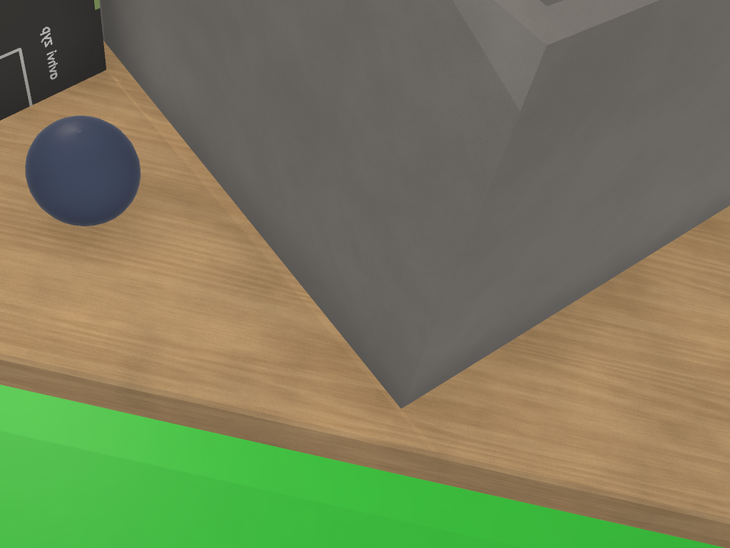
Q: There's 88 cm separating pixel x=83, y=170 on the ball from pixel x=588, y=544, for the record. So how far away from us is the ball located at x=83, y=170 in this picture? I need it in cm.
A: 33 cm.
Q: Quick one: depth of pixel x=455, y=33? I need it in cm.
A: 21.9 cm.
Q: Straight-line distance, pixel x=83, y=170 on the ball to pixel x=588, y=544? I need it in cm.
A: 88 cm.
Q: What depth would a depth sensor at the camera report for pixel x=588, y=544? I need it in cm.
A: 103.3 cm.
